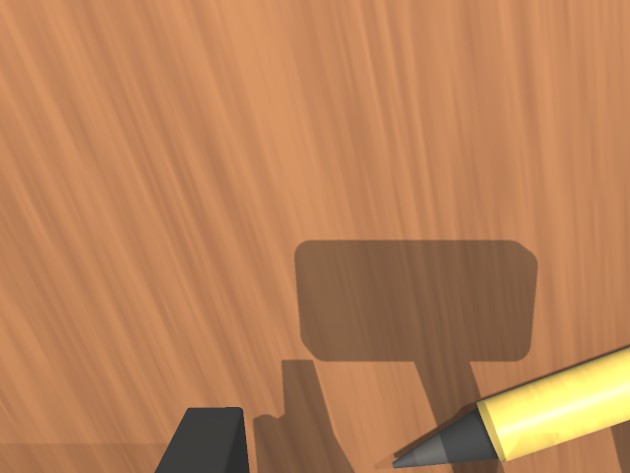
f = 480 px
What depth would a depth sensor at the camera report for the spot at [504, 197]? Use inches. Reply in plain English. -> About 5.2 inches from the camera.
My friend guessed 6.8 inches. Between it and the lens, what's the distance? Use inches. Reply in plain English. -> Roughly 5.2 inches.
